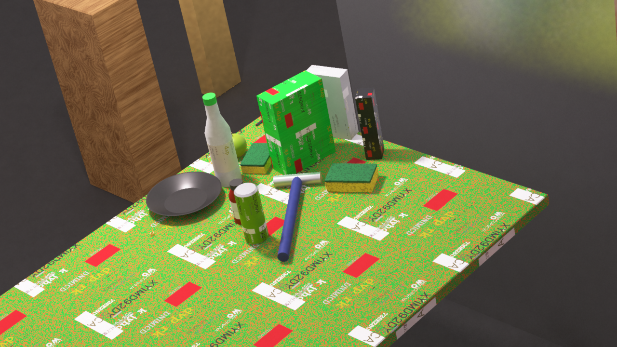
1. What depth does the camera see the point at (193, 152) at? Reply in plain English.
4.88 meters from the camera.
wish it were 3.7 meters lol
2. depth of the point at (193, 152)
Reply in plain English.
Depth: 4.88 meters.
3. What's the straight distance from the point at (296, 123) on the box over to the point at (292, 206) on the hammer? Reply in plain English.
Looks like 0.21 meters.
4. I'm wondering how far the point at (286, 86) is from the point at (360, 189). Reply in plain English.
It comes to 0.29 meters.
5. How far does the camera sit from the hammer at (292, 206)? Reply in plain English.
3.11 meters, roughly.
